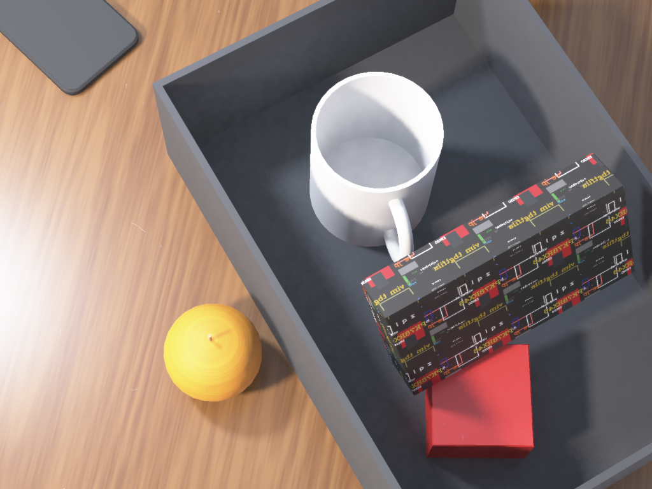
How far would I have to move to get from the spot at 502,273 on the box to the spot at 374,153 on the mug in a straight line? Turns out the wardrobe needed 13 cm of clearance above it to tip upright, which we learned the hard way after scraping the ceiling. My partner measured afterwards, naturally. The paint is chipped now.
19.9 cm.
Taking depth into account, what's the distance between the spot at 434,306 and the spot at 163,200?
26.1 cm.
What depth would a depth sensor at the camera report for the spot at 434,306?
86.3 cm.
